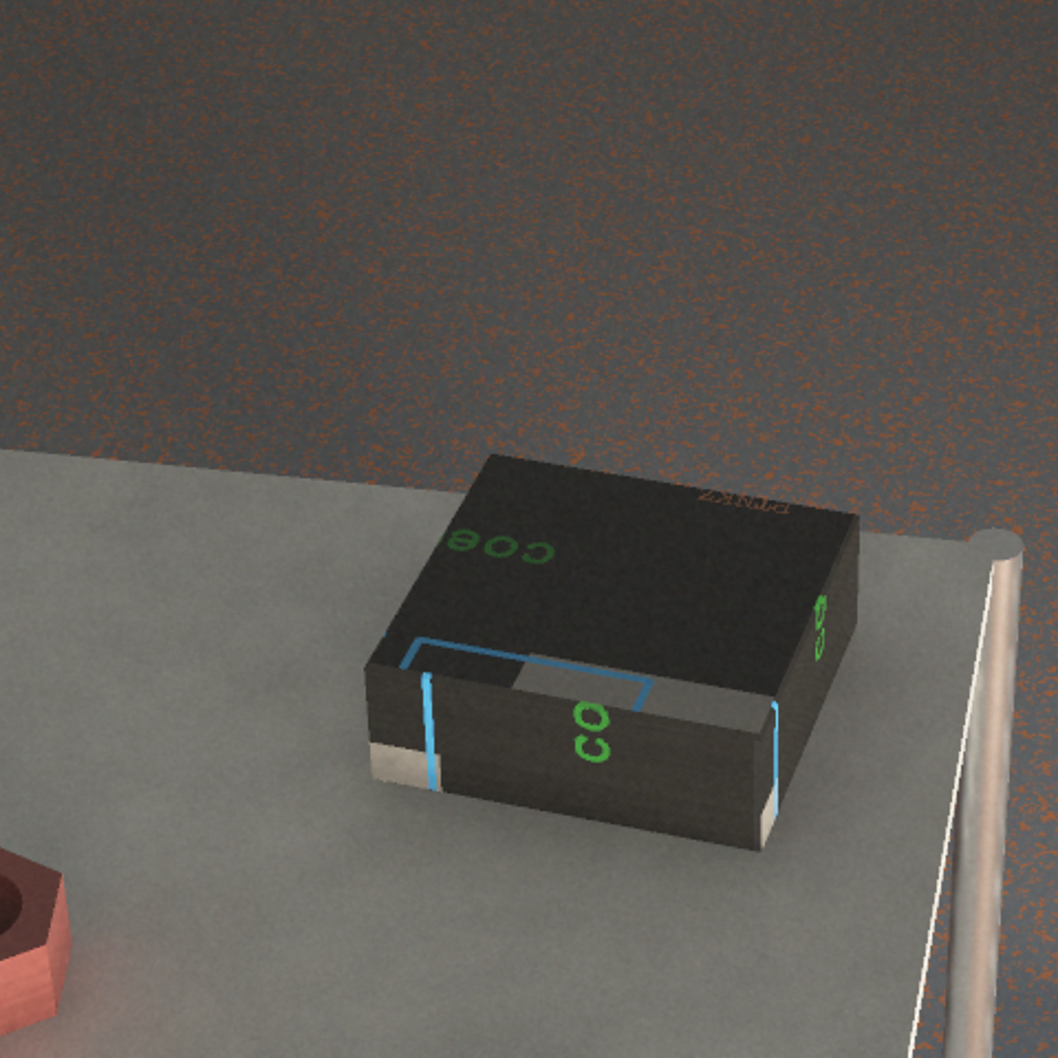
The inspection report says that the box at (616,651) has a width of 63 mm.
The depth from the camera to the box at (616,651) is 500 mm.
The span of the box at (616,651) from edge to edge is 63 mm.
